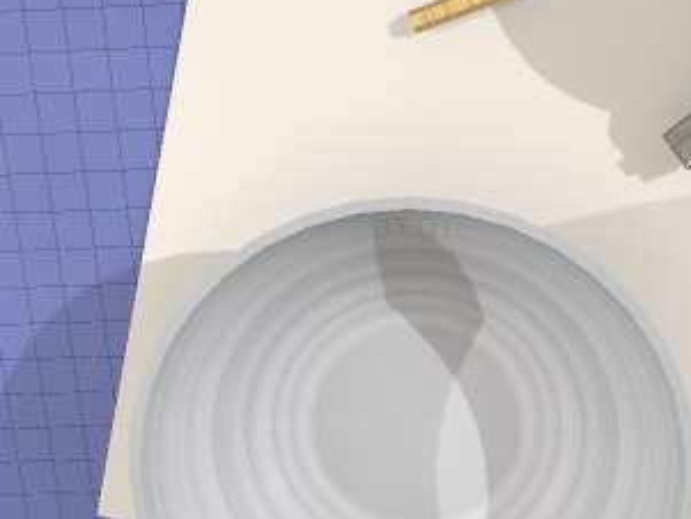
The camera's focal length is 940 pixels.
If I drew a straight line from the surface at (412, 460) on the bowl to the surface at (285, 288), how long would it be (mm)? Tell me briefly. 67 mm or so.
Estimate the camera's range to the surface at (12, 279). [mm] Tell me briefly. 287 mm, roughly.
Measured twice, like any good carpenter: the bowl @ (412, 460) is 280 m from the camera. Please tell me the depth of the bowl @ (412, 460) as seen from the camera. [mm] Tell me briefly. It looks closer to 278 mm, so I'd double-check that 280 m.
